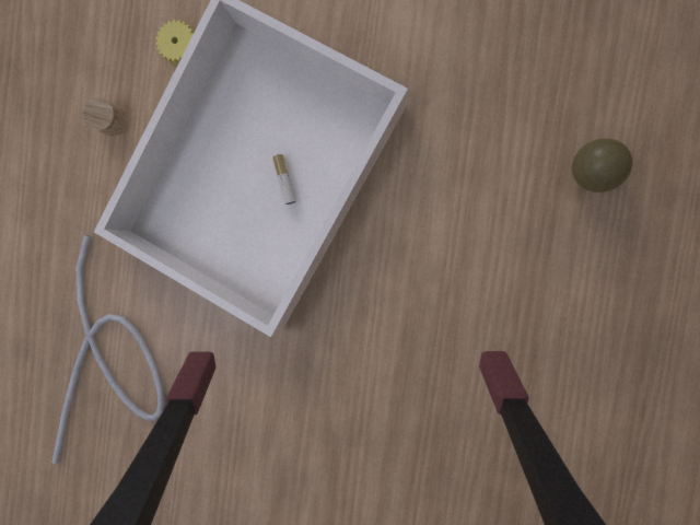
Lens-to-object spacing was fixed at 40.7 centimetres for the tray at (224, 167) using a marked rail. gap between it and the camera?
40.7 centimetres

